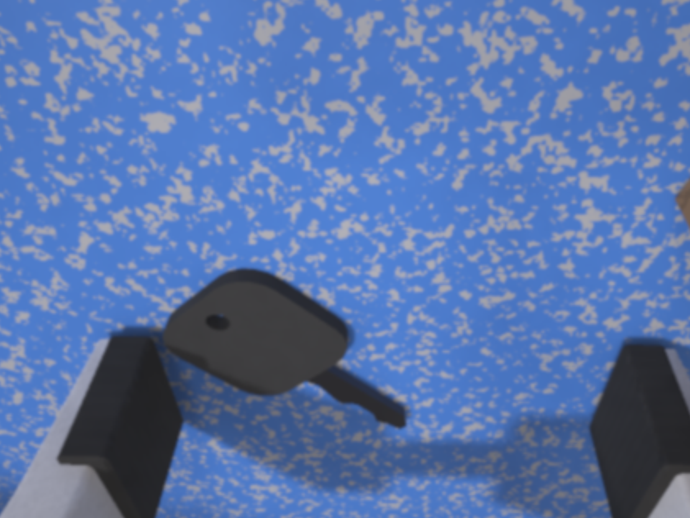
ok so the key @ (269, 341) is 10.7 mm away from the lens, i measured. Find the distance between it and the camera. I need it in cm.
I think there's been a mix-up: it looks like 10.7 cm, not 10.7 mm.

